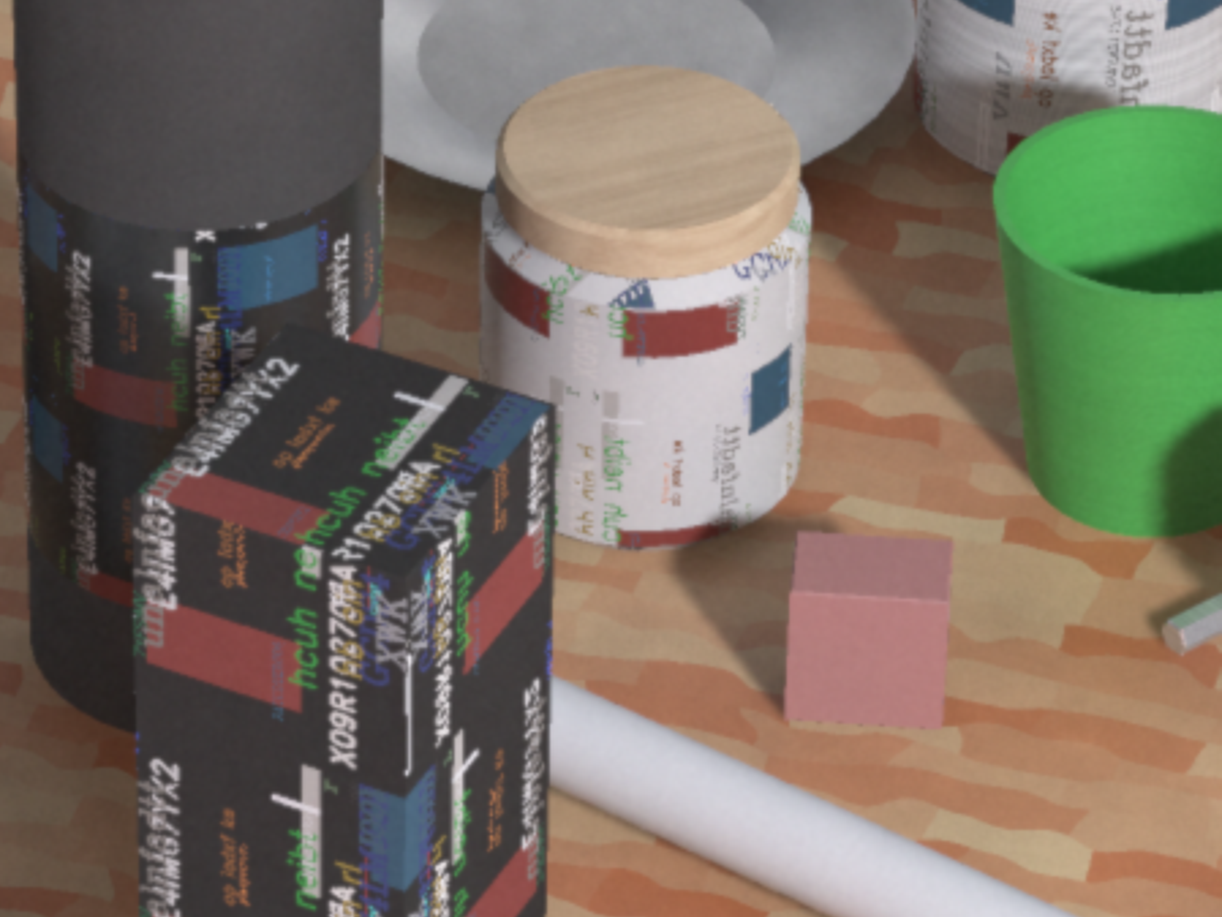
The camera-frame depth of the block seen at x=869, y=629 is 2.02 meters.
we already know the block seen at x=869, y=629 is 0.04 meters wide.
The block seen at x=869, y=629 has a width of 0.04 meters.
